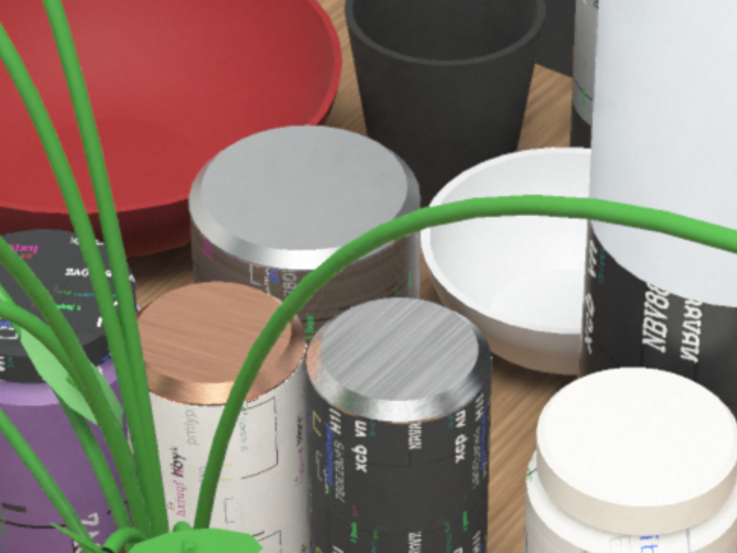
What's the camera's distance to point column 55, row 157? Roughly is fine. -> 62 centimetres
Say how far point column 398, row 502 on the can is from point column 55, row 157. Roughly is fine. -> 20 centimetres
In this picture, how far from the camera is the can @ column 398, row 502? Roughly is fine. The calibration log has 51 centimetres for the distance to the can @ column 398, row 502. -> 51 centimetres
